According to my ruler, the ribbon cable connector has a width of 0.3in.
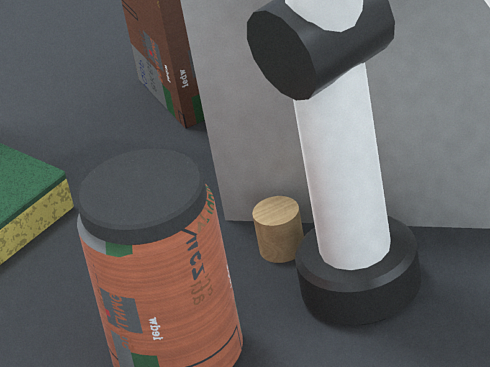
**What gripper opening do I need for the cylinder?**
1.1in, roughly.

